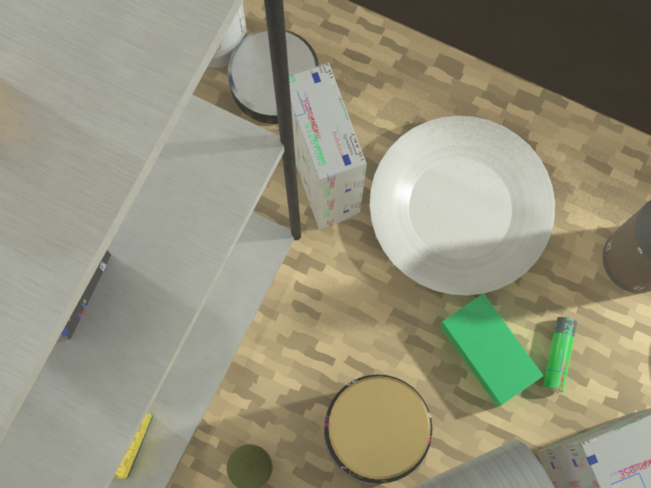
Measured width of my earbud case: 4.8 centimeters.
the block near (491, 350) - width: 4.9 centimeters
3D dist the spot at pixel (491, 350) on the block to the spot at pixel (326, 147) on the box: 24.8 centimeters
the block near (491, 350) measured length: 8.7 centimeters
